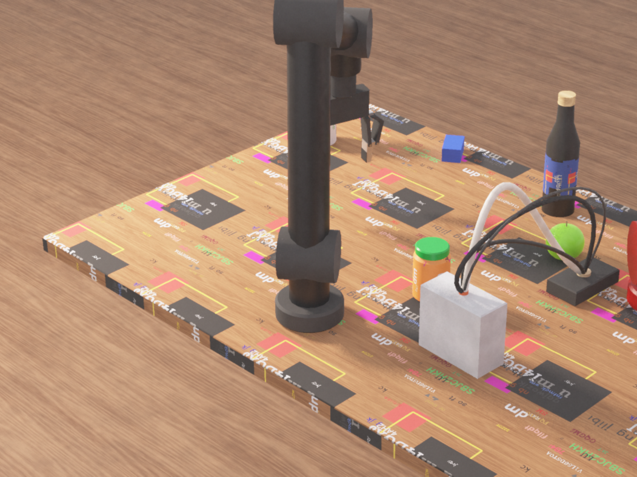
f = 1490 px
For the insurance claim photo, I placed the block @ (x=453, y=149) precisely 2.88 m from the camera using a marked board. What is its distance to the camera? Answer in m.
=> 2.88 m.
